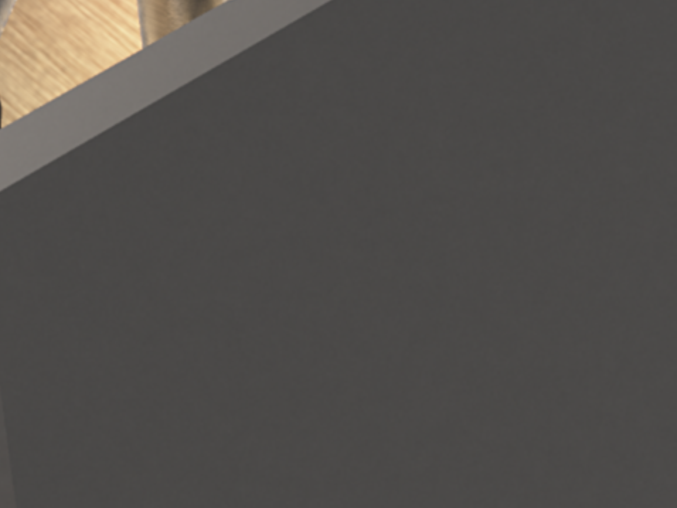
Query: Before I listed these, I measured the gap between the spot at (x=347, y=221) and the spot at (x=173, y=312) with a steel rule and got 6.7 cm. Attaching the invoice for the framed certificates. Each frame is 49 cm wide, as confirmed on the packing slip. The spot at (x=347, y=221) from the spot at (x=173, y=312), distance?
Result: 6.7 cm.
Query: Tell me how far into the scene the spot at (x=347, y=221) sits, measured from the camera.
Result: 82.9 cm.
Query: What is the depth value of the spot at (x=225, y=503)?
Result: 87.2 cm.
